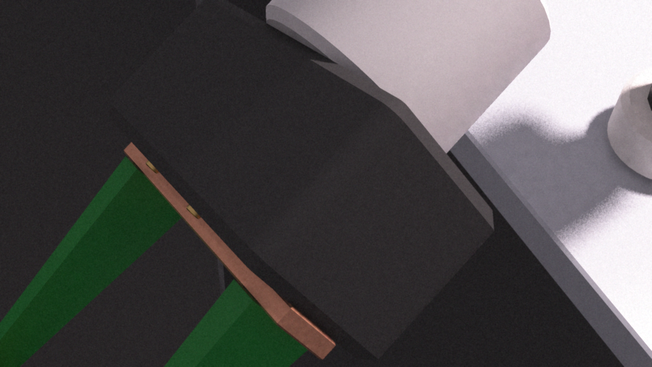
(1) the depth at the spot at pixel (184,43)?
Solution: roughly 12.1 in
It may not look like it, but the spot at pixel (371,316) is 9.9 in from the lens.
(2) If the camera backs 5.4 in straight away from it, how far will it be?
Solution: 15.3 in
